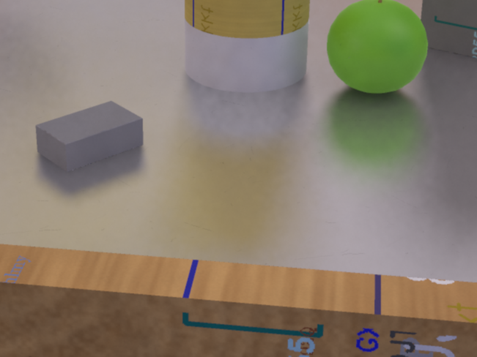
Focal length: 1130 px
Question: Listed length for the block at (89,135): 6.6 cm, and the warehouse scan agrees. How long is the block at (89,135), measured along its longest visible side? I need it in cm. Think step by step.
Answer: Physical size: about 6.6 cm (your figure)
So the length is 6.6 cm.
